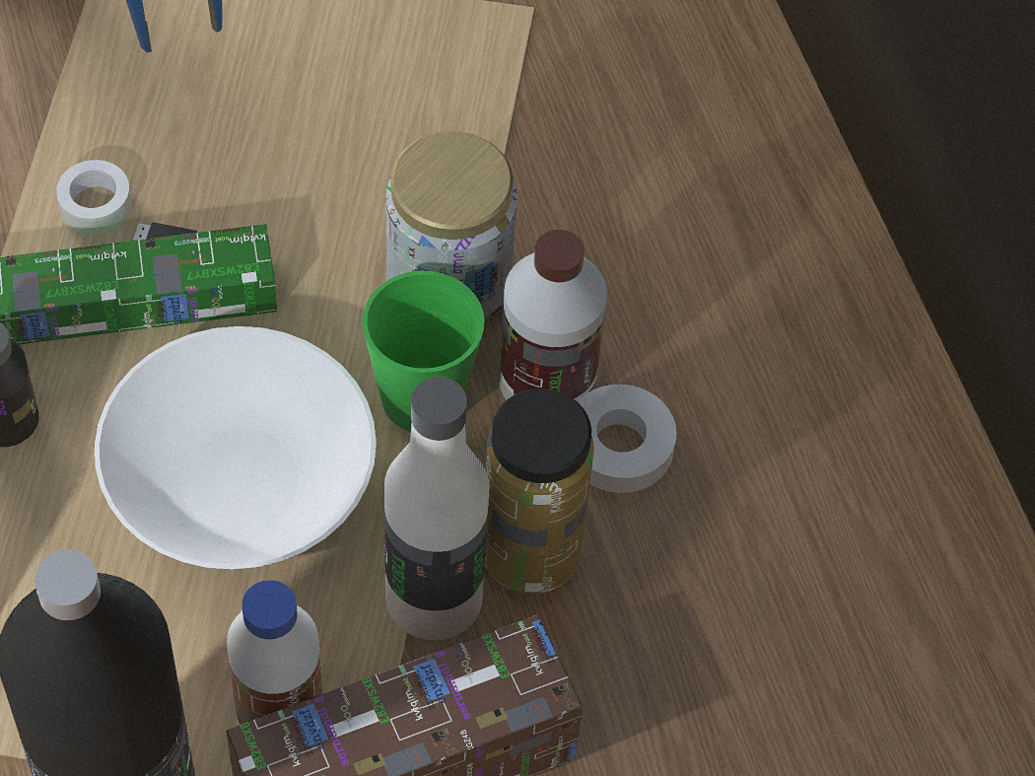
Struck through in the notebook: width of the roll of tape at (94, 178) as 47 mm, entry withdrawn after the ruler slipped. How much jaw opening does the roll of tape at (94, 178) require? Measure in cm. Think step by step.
Depth ≈ 165.2 cm
Opposite edges: (58, 203), (129, 191)
Span in pixels = sqrt((129 - 58)^2 + (203 - 191)^2) = 72 px
Focal length ≈ 2440 px
Real span = depth * span in pixels / focal length = 165.2 * 72 / 2440 = 4.9 cm
